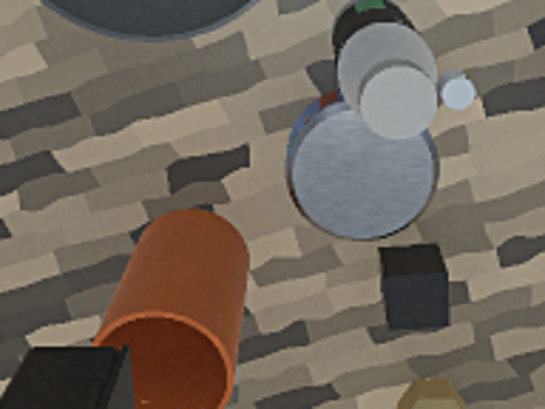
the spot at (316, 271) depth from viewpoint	48 cm
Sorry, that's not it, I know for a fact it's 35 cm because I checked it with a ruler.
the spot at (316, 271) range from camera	35 cm
